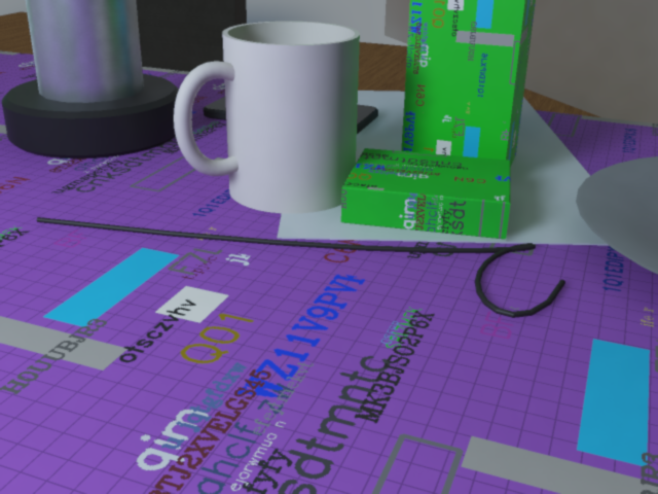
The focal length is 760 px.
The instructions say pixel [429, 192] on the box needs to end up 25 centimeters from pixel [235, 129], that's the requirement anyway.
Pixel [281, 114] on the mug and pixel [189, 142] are 5.6 centimeters apart.
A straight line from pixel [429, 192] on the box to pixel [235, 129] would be 12.2 centimeters long.
